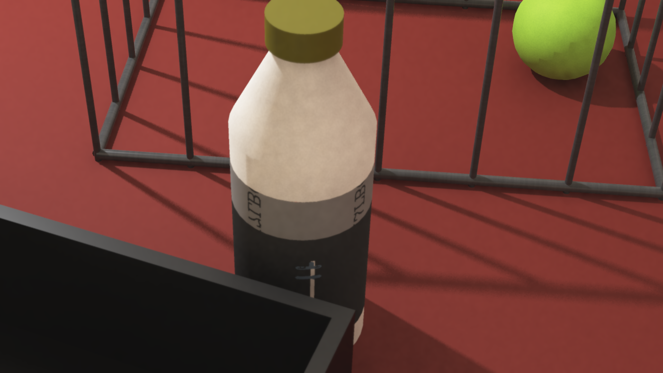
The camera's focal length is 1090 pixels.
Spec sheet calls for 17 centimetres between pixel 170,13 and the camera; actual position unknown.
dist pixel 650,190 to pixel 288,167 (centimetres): 25
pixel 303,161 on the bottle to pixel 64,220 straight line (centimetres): 20
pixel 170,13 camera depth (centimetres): 72
